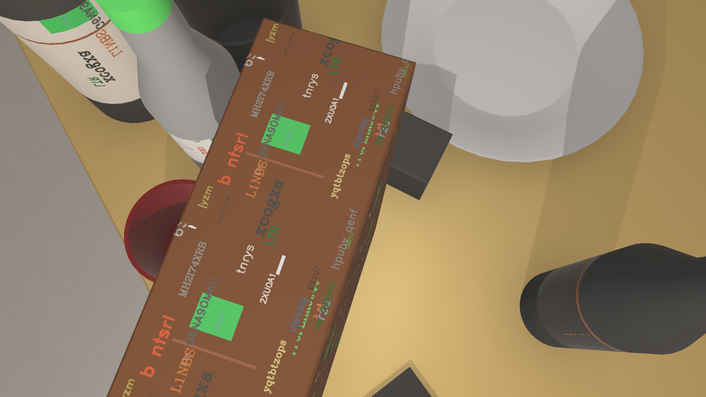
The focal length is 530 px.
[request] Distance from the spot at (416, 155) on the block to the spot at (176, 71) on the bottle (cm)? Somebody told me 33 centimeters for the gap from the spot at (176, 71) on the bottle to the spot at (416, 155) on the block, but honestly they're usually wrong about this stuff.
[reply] 18.9 centimetres
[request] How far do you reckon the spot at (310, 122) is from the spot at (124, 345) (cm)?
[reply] 115.2 centimetres
